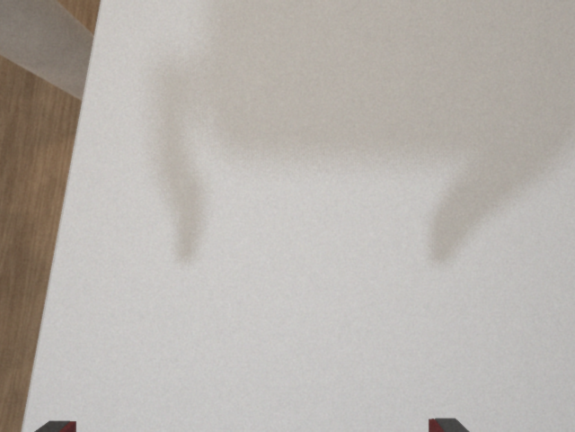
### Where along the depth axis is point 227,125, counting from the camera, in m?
0.241 metres.

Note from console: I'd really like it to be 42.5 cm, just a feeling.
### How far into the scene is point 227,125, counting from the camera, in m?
0.241 metres.

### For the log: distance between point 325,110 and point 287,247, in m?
0.073 metres.

